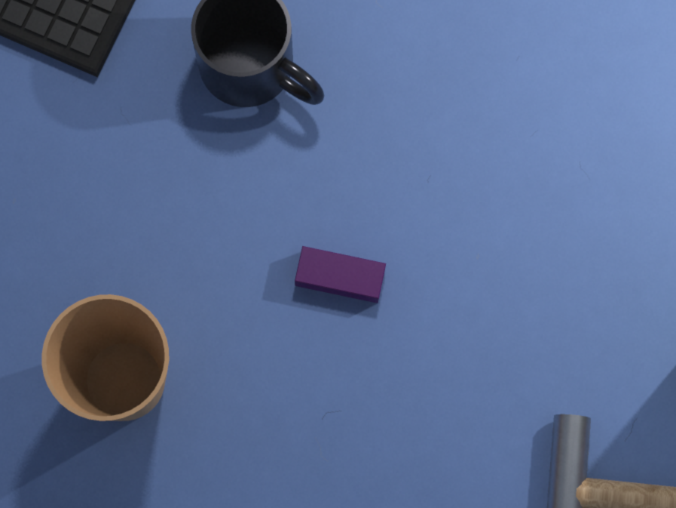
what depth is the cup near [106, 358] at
The cup near [106, 358] sits 1.29 metres from the camera.
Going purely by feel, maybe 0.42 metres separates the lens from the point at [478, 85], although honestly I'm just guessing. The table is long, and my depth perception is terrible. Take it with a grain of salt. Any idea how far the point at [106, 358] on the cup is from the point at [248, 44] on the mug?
The segment joining the point at [106, 358] on the cup and the point at [248, 44] on the mug has a length of 0.26 metres.
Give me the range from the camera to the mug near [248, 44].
The depth of the mug near [248, 44] is 1.34 metres.
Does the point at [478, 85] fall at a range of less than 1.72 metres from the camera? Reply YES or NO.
YES
